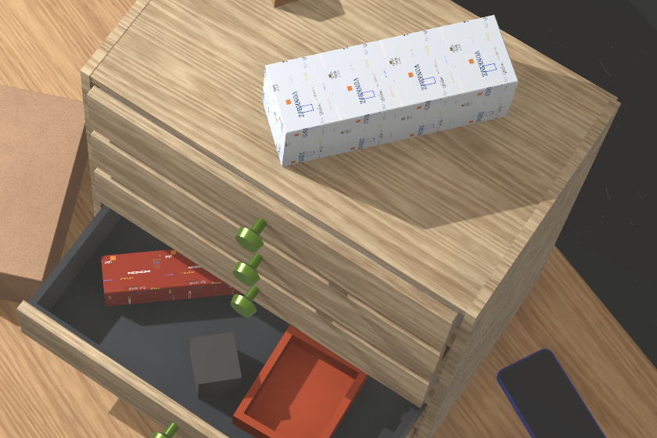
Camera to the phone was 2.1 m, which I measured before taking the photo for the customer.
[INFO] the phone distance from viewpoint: 2.1 m
